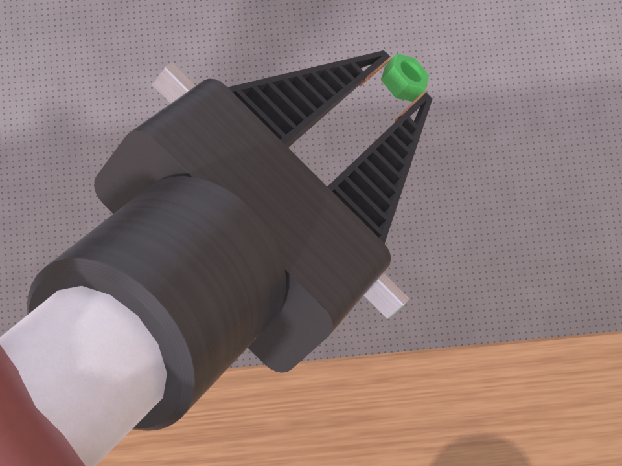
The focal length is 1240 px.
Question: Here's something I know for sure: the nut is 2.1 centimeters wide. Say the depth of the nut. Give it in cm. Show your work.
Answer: Actual size ~ 2.1 cm, as given
Endpoints: (389, 61), (420, 93)
Size in the image = sqrt((420 - 389)**2 + (93 - 61)**2) = 45 px
Depth = focal length * actual size / size in the image = 1240 * 2.1 / 45 = 57.9 cm
